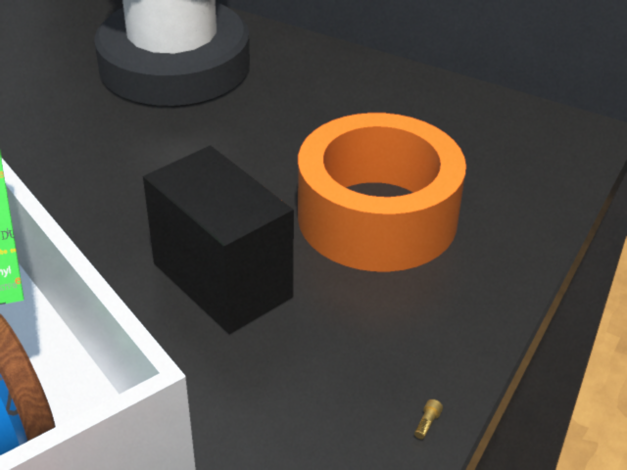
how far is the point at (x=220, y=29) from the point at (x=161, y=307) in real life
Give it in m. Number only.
0.28

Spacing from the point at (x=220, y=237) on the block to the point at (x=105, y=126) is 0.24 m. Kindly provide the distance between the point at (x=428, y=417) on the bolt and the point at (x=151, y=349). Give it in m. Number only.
0.155

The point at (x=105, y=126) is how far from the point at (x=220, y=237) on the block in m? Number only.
0.24

